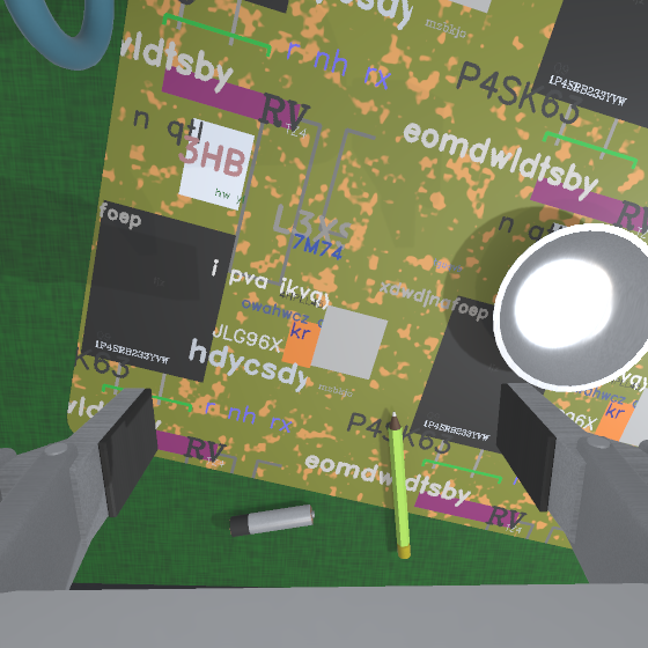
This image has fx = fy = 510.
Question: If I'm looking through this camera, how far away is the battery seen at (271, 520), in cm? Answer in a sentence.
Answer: Along the camera's viewing axis, the battery seen at (271, 520) is 26.9 cm out.

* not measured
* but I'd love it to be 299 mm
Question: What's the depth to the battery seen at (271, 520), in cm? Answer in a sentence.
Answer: The depth of the battery seen at (271, 520) is 26.9 cm.

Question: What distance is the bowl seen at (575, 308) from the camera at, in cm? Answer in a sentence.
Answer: The bowl seen at (575, 308) sits 24.5 cm from the camera.

